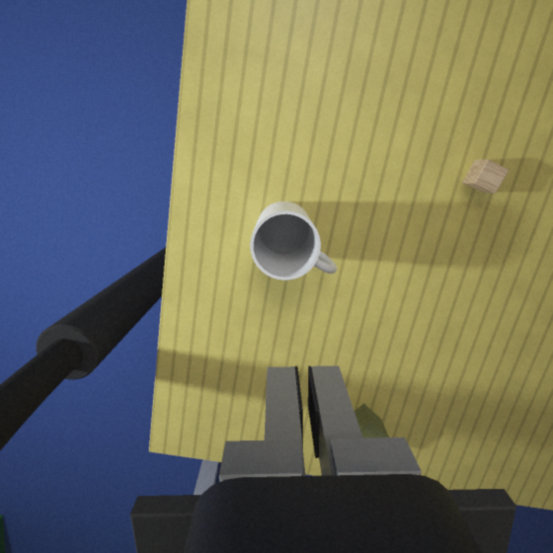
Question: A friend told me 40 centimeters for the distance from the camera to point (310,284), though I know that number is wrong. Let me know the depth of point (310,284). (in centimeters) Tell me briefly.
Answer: 50.4 centimeters from the camera.

